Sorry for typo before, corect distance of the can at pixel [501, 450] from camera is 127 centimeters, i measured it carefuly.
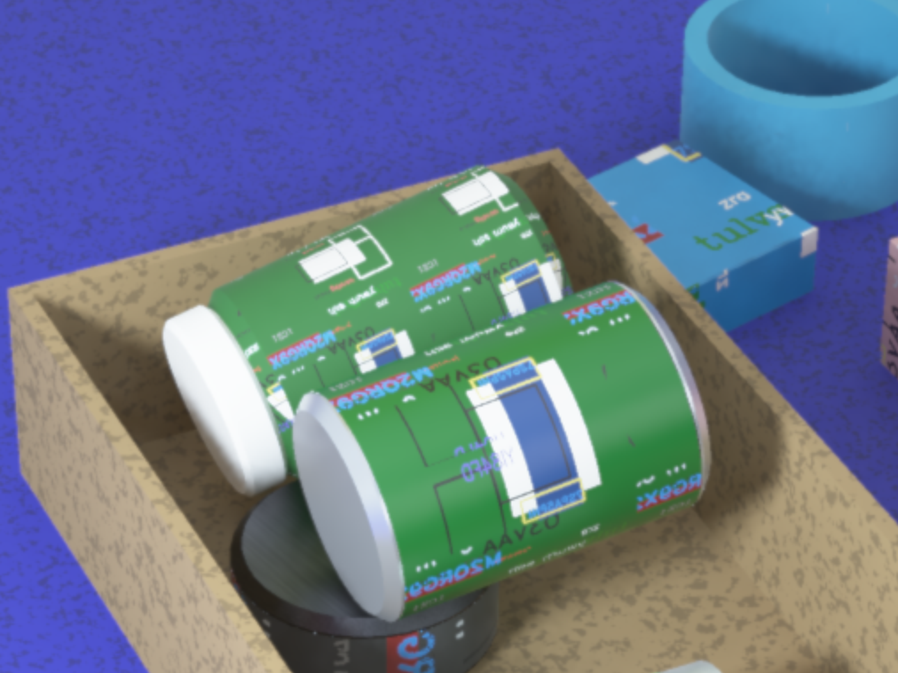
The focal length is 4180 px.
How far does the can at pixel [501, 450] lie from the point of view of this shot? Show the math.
Distance = 127.0 cm (given)
So the depth is 127.0 cm.
